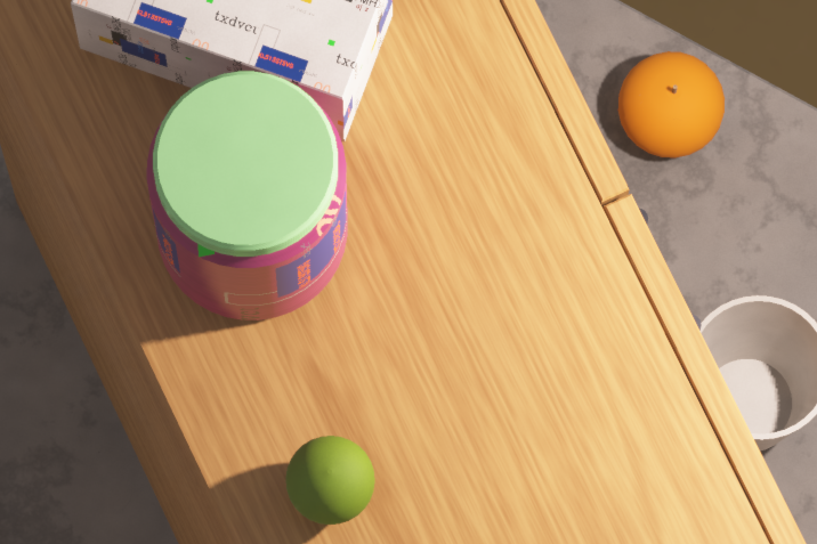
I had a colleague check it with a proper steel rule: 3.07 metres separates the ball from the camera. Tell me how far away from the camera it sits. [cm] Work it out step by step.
Distance from the camera = 307.0 cm (from the question)
There's nothing to calculate: the depth is 307.0 cm.
